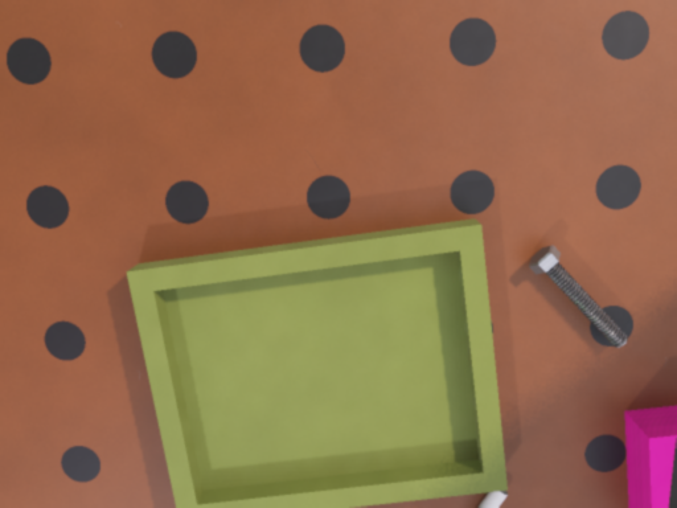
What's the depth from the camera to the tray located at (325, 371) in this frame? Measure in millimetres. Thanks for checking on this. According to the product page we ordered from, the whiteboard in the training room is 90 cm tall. about 237 millimetres
